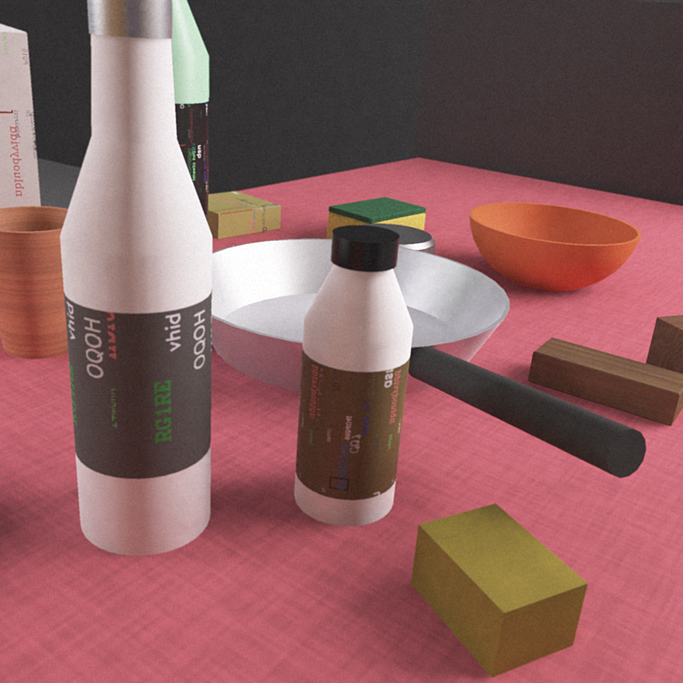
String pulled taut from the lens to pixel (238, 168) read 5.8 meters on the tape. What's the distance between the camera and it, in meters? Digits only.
5.8
